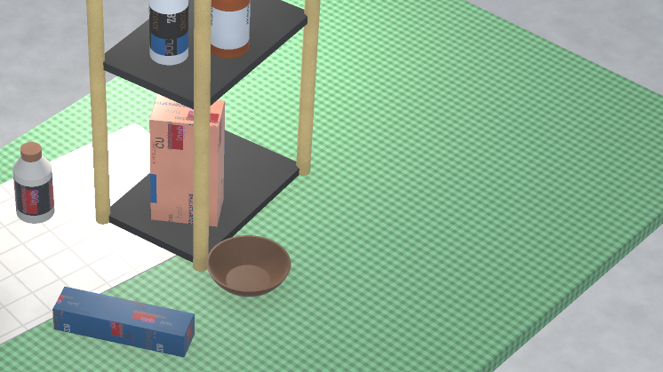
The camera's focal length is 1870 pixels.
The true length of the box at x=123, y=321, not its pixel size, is 0.19 metres.
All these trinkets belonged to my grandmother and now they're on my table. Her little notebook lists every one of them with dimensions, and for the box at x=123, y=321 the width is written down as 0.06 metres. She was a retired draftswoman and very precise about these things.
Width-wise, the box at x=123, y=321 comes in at 0.06 metres.
